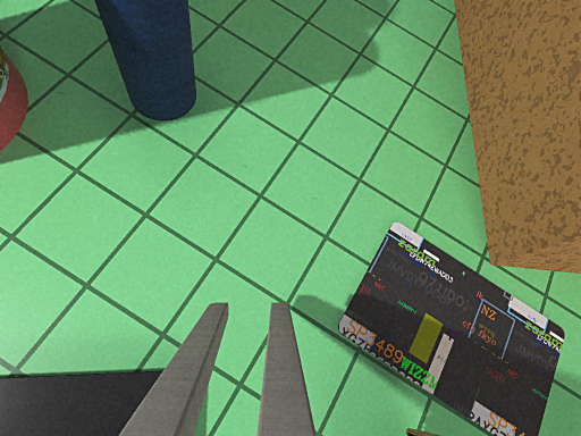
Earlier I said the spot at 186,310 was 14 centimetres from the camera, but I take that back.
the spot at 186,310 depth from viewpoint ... 13 centimetres
